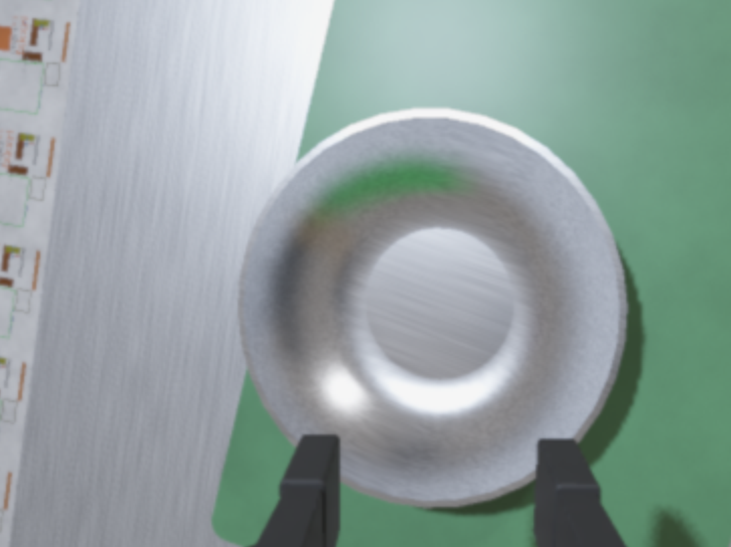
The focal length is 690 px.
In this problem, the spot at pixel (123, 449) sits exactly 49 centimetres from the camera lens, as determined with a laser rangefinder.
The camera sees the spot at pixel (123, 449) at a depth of 49 centimetres.
